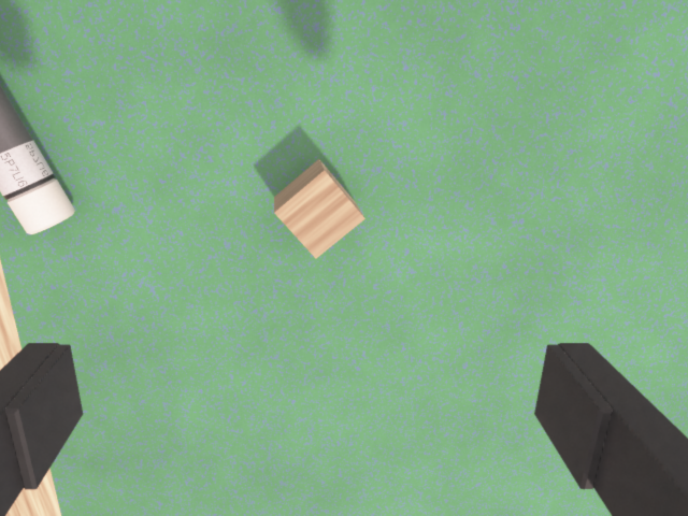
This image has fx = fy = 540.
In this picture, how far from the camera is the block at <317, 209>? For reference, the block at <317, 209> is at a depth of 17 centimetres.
The answer is 17 centimetres.
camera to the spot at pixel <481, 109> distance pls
The camera is 18.7 centimetres from the spot at pixel <481, 109>.
